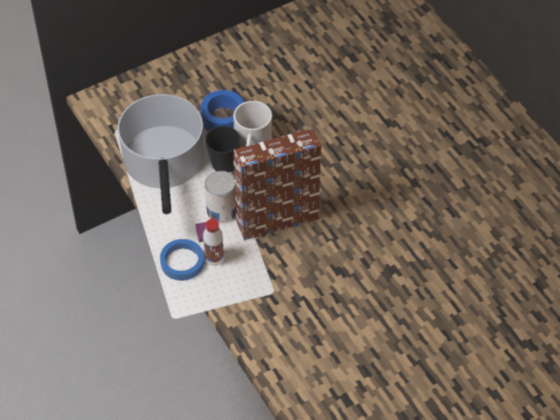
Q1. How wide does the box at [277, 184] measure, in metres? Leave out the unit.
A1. 0.19

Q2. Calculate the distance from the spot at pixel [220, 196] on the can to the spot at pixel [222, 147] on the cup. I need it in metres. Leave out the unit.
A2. 0.22

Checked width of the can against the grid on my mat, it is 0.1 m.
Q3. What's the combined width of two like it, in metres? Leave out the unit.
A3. 0.2

